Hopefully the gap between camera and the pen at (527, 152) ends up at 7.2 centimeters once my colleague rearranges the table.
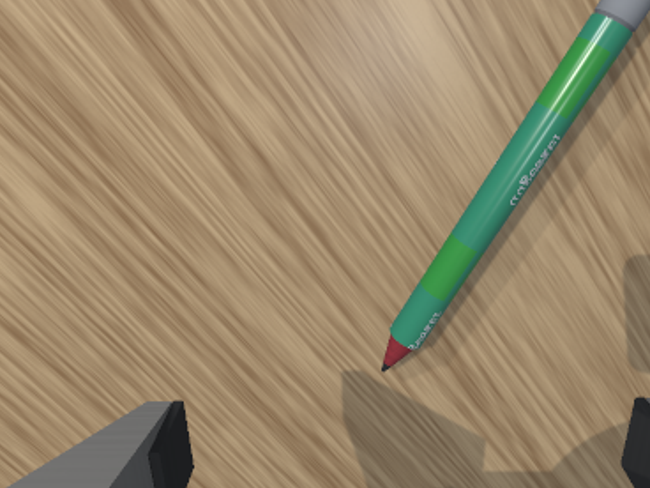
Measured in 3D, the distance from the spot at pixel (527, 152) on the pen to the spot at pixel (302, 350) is 8.8 centimeters.
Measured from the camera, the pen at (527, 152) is 13 centimeters away.
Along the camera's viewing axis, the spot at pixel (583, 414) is 17.1 centimeters out.
